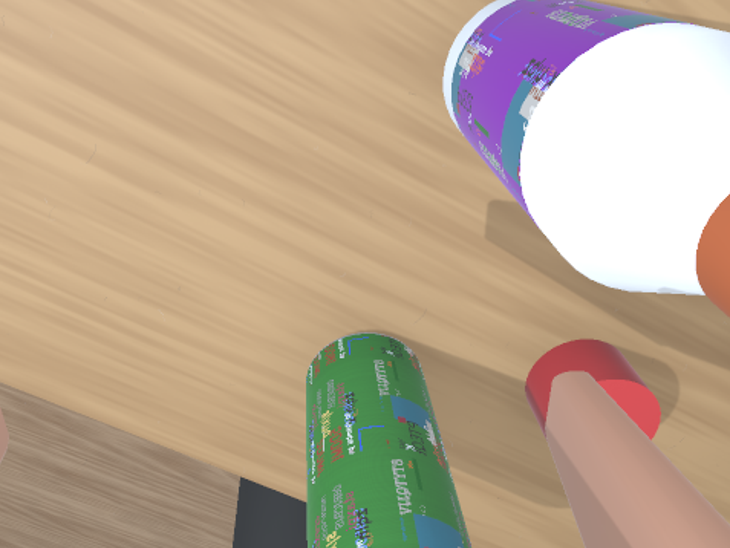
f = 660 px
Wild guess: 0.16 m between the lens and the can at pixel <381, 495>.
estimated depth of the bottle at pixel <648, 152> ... 0.13 m
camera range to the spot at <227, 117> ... 0.24 m
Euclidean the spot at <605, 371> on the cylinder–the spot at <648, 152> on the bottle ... 0.17 m
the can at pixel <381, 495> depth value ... 0.21 m
